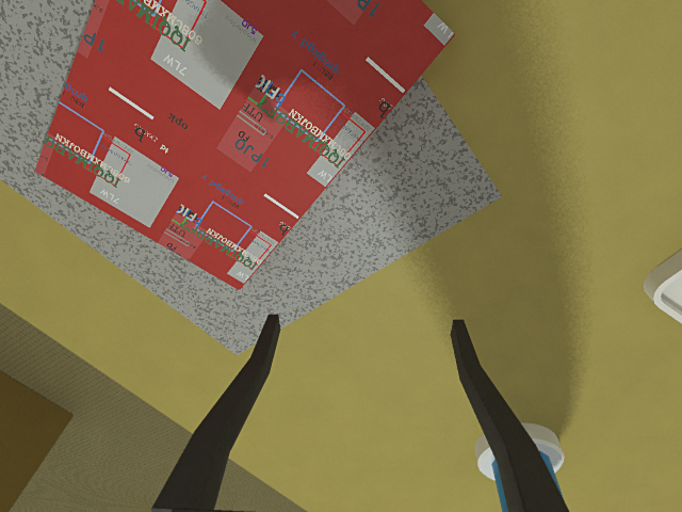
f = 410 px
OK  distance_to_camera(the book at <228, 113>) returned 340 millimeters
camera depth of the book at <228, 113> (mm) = 340
